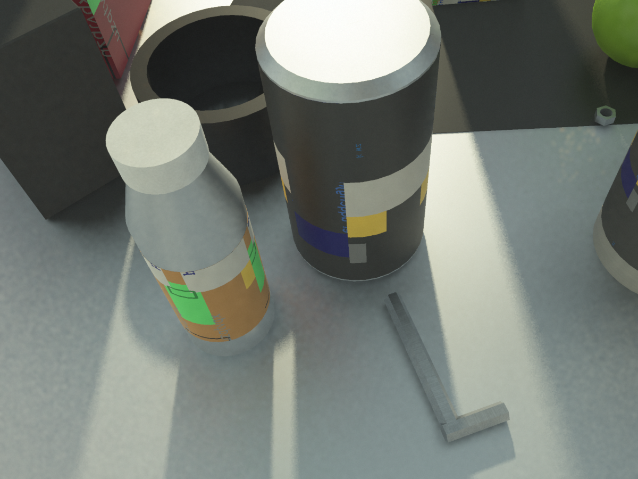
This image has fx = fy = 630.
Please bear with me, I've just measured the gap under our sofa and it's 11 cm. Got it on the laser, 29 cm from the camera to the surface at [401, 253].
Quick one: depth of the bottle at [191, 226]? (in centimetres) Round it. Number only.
21

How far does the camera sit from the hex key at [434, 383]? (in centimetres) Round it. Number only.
26

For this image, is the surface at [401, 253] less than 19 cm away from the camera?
no

